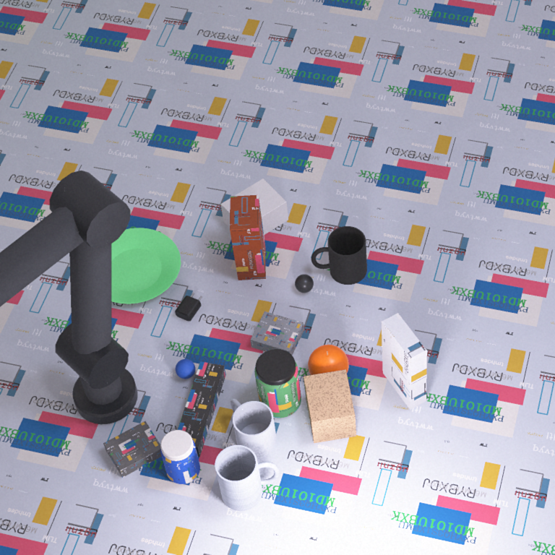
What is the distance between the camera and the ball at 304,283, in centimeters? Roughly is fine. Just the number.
291
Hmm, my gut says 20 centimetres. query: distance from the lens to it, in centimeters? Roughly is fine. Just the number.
291
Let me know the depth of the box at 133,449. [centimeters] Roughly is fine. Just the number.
270
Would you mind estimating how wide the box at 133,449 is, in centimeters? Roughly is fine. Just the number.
9
